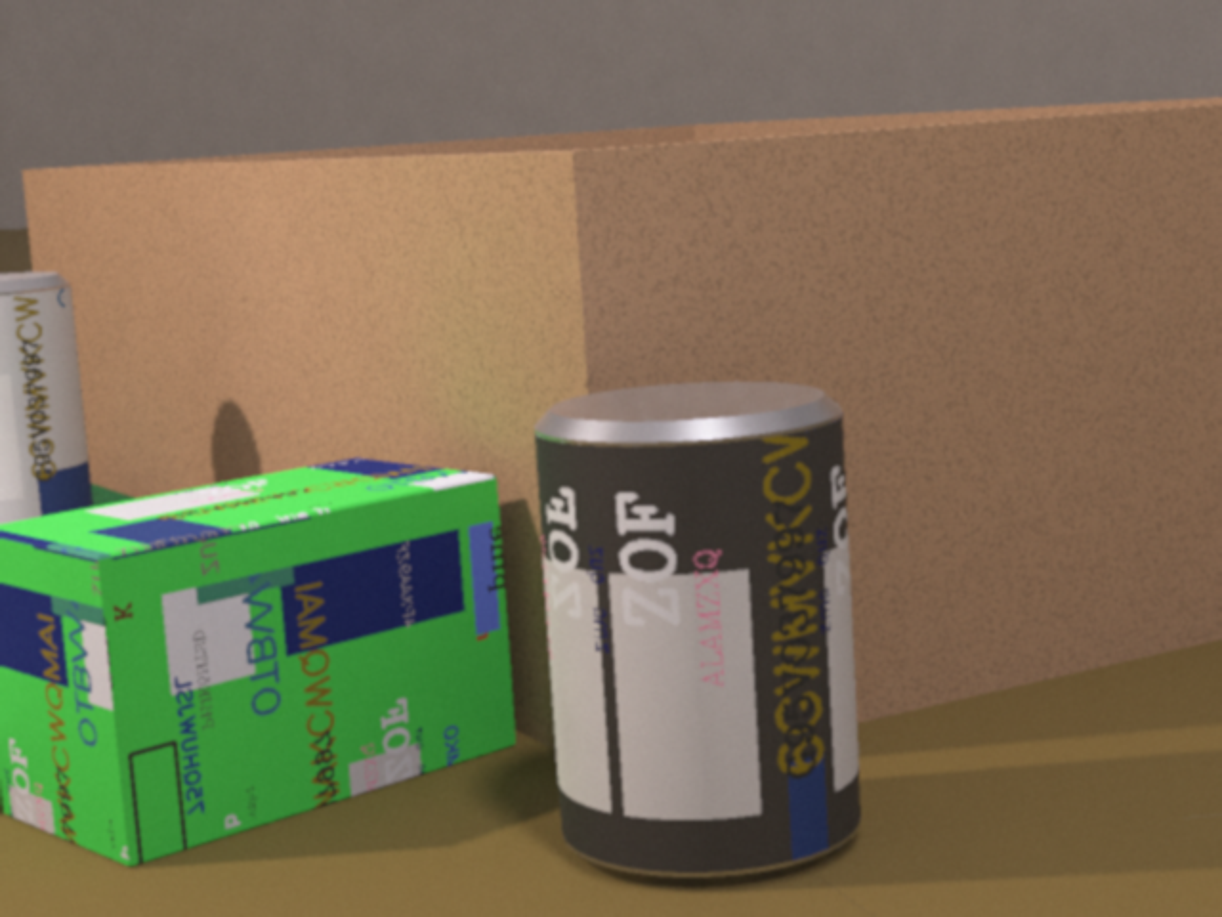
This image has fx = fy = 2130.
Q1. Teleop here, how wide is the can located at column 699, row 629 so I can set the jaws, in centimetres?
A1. ~7.3 centimetres

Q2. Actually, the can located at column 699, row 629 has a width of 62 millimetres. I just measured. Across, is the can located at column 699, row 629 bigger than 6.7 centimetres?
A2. No

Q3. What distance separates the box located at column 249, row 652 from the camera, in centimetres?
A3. ~47.2 centimetres

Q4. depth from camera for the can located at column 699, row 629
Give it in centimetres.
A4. ~41.1 centimetres

